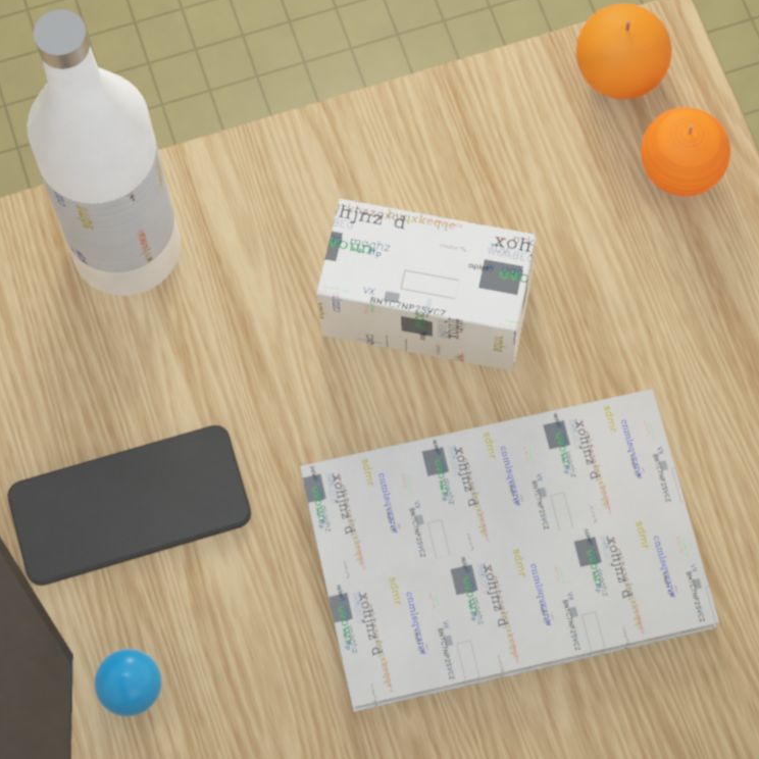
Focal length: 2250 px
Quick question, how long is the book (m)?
0.24
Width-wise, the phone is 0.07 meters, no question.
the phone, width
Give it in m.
0.07
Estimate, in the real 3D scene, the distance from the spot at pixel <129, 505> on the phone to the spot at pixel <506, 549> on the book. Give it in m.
0.24
